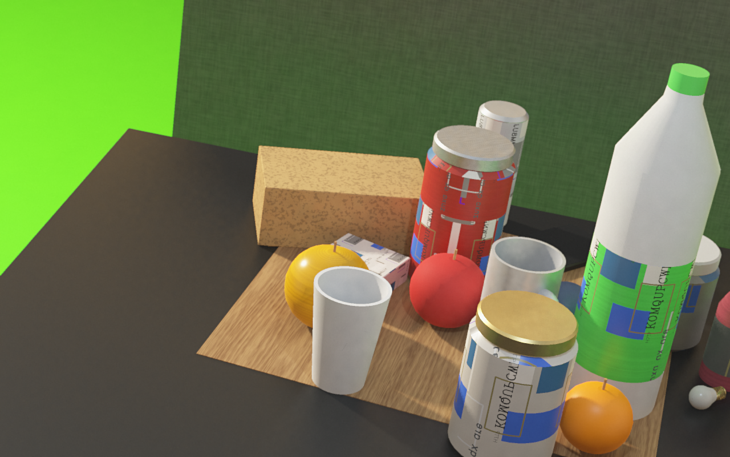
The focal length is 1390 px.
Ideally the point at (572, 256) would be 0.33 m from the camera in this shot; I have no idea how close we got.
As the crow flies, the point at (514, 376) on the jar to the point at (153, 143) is 0.666 m.
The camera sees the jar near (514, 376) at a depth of 1.078 m.
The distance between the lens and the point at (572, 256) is 1.473 m.
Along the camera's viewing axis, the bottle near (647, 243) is 1.142 m out.
